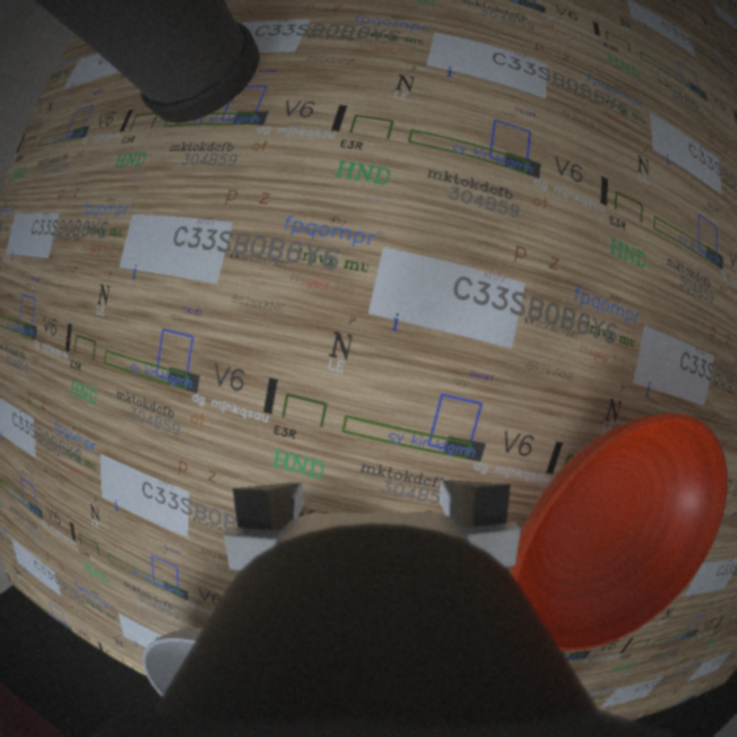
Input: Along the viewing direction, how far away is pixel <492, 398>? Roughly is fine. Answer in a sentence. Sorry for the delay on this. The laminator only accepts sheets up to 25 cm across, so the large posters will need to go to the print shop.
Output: The camera sees pixel <492, 398> at a depth of 20 cm.
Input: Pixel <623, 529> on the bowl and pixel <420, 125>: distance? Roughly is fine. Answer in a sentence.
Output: The Euclidean distance from pixel <623, 529> on the bowl to pixel <420, 125> measures 30 cm.
